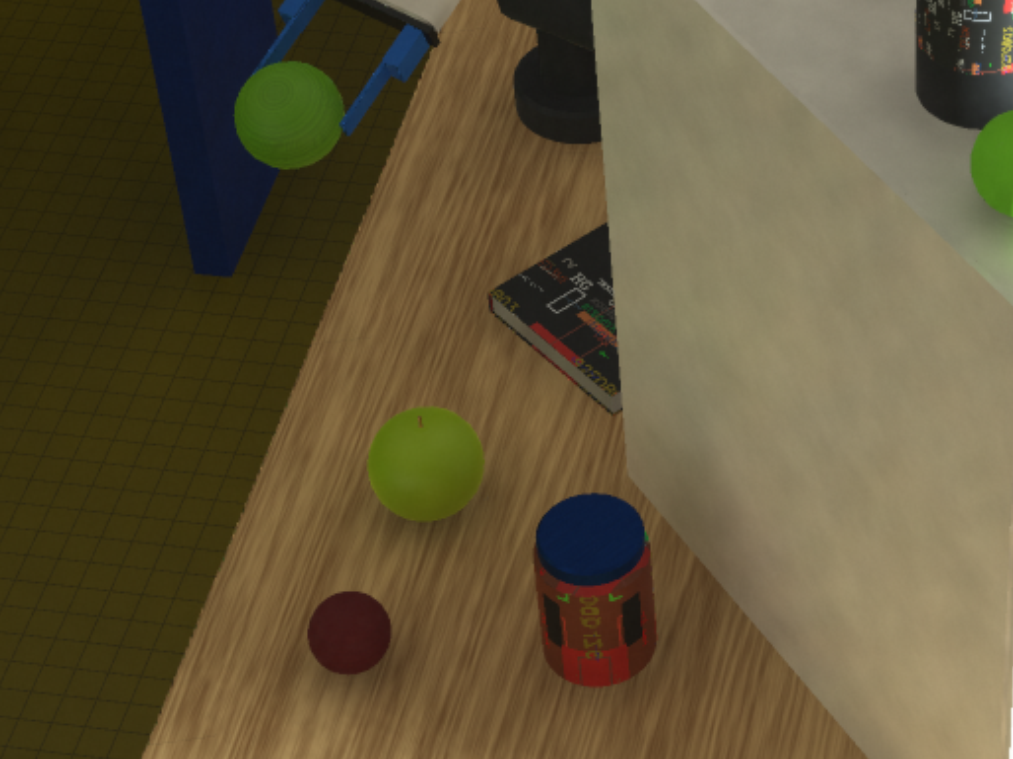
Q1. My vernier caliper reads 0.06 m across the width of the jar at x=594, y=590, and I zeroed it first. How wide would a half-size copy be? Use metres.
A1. 0.03 m

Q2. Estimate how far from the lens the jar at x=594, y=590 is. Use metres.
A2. 1.59 m

